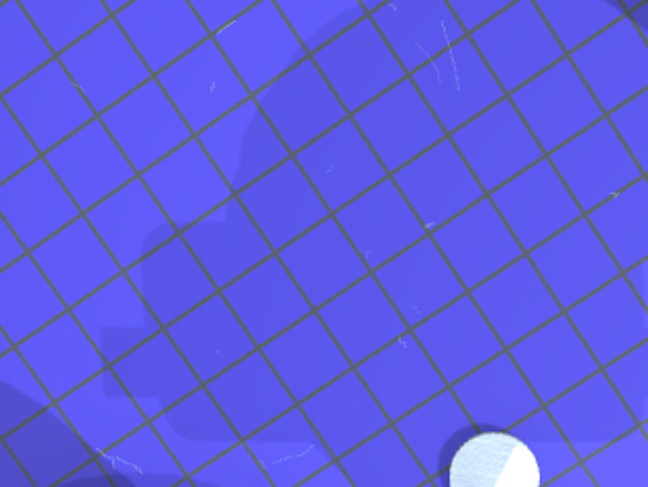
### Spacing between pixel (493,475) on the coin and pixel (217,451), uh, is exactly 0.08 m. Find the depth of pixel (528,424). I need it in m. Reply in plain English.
That's 0.259 meters.

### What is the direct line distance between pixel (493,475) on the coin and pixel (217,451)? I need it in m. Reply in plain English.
From what you told me, 0.08 meters.

